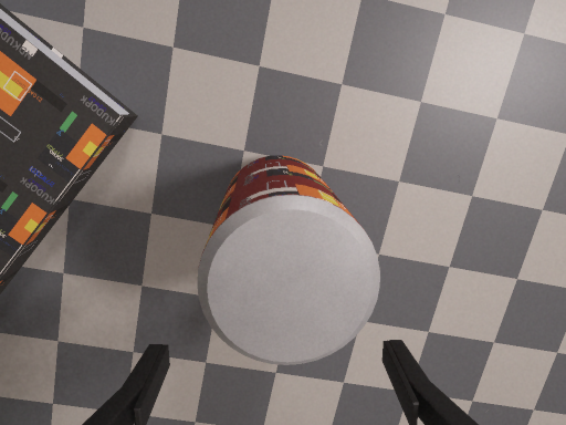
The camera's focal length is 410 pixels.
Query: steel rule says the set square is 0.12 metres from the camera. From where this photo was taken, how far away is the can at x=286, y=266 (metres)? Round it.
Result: About 0.14 metres.
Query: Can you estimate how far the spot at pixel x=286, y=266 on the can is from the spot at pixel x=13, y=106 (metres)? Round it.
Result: approx 0.17 metres
